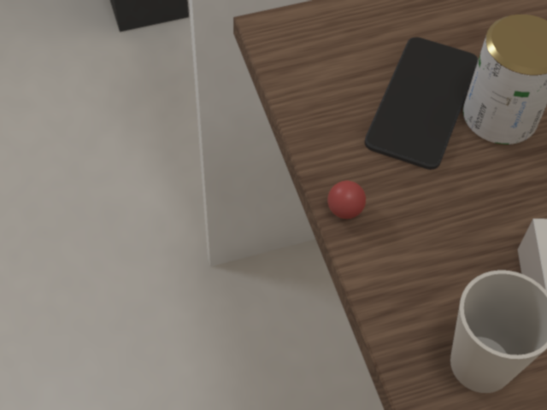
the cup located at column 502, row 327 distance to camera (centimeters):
74.5
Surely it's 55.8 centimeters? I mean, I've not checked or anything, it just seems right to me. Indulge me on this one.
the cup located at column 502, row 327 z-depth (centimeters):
74.5
